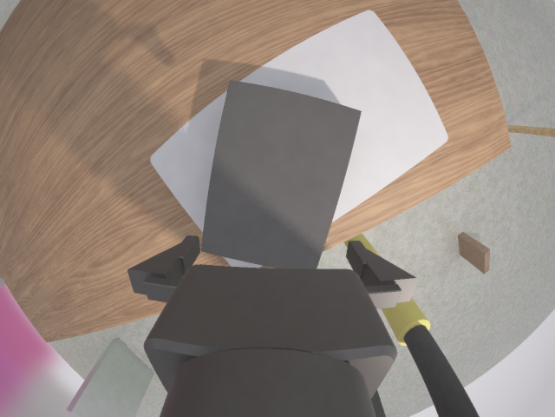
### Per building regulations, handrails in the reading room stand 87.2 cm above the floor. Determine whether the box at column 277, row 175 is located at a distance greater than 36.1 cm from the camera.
No

